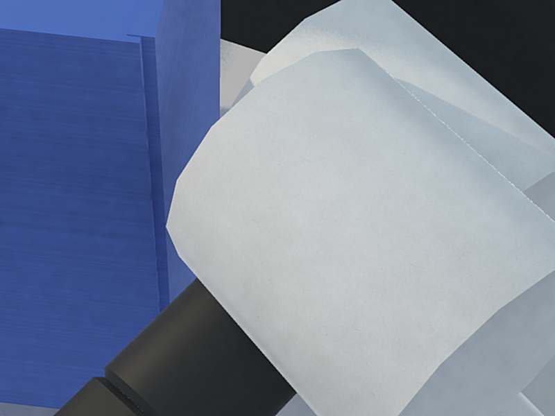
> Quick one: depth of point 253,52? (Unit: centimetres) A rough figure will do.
90
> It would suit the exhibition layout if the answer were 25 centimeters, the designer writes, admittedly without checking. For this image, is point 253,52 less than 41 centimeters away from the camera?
no
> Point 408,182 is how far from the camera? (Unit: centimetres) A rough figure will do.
36
